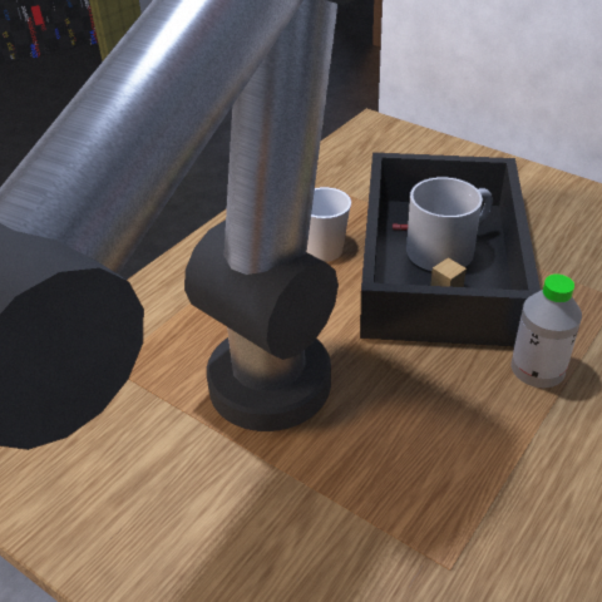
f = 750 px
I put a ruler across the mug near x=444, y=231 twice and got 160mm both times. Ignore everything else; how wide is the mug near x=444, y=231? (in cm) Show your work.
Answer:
Physical size = 16.0 cm (from the question)
There's nothing to calculate: the width is 16.0 cm.
